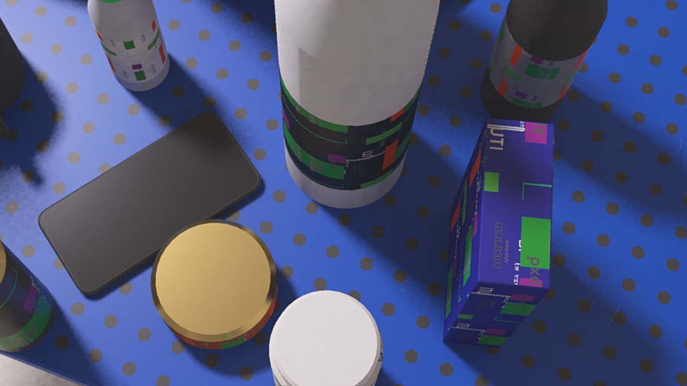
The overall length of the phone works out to 0.15 m.
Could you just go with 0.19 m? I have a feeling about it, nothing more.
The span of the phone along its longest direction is 0.15 m.
